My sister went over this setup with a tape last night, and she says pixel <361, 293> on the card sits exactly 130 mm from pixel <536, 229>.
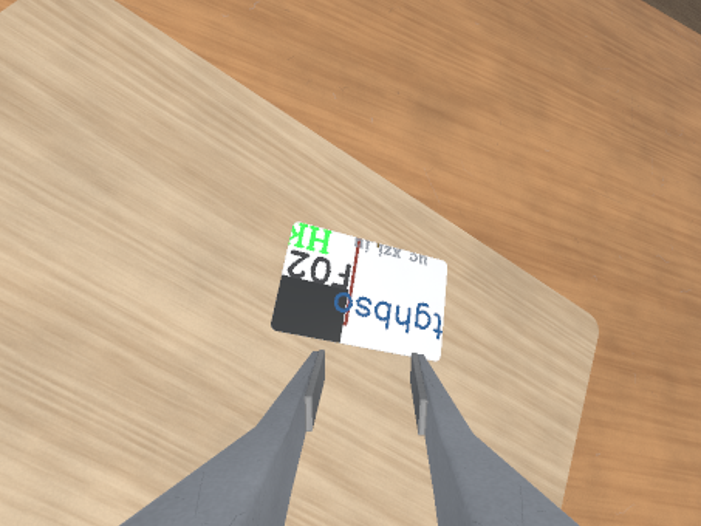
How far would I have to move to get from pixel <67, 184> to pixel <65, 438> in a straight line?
around 104 mm

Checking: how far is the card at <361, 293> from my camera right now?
around 203 mm

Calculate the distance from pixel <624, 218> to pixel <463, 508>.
around 290 mm

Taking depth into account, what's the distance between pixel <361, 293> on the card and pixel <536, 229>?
130 mm

